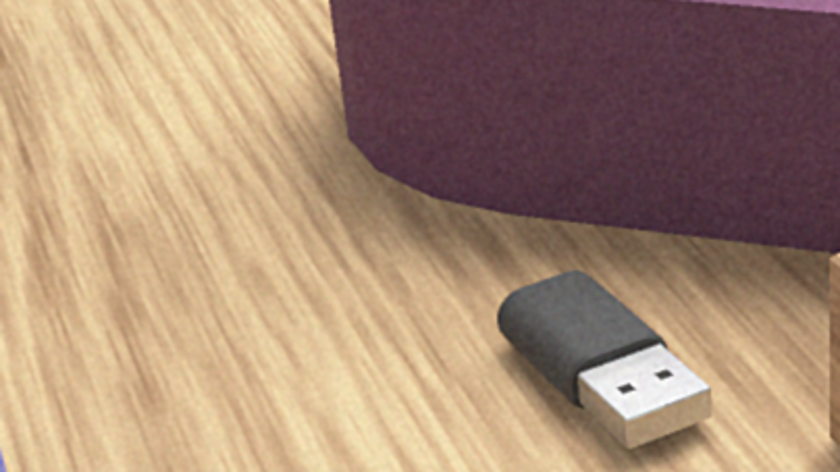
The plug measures 13 mm across.
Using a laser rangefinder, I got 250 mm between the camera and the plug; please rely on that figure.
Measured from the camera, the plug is 250 mm away.
